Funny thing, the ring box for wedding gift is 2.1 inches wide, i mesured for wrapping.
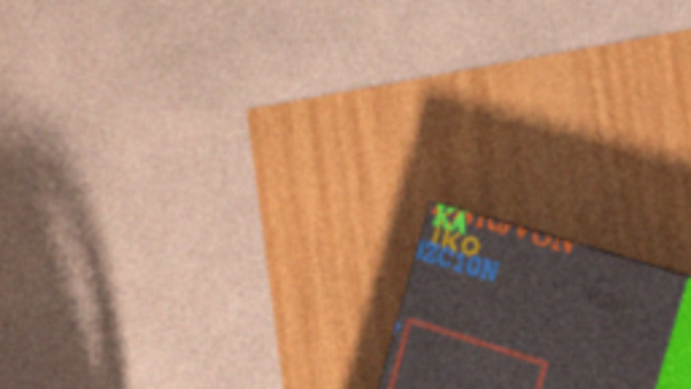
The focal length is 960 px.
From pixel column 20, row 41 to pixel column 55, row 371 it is 5.8 inches.
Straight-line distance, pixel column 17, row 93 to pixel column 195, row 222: 4.1 inches.
